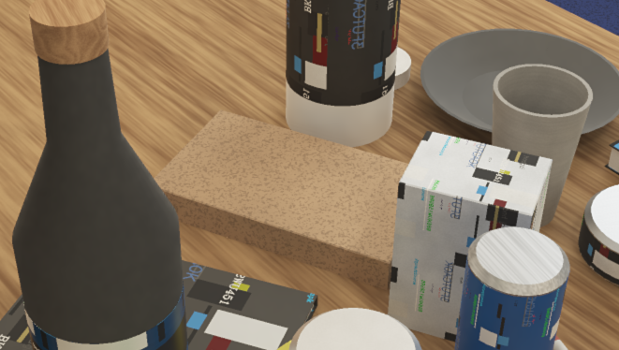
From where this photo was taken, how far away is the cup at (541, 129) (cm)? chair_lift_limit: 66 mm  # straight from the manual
approximately 73.4 cm

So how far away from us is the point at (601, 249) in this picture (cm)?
approximately 74.2 cm

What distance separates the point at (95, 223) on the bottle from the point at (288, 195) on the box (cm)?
approximately 32.5 cm

